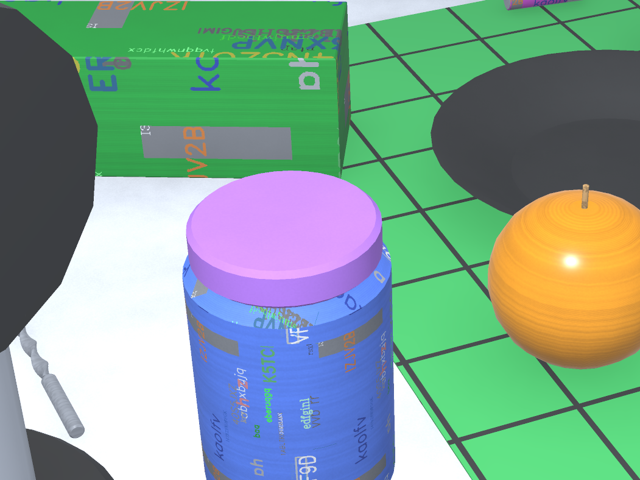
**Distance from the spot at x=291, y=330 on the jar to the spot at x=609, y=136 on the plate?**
33.5 cm.

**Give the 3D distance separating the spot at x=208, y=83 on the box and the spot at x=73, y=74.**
33.5 cm.

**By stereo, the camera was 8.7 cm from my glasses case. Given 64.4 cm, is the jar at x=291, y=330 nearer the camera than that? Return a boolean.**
True

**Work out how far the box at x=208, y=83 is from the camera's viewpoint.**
72.8 cm.

